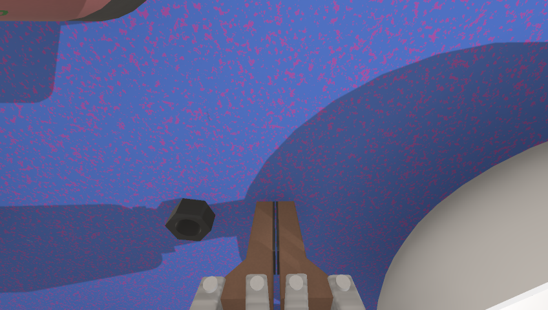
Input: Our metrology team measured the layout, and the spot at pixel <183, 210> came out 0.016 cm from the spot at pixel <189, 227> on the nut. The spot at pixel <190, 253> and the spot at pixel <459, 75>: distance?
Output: about 0.16 m
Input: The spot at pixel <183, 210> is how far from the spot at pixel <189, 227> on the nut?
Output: I think there's been a mix-up: it looks like 0.016 m, not 0.016 cm.
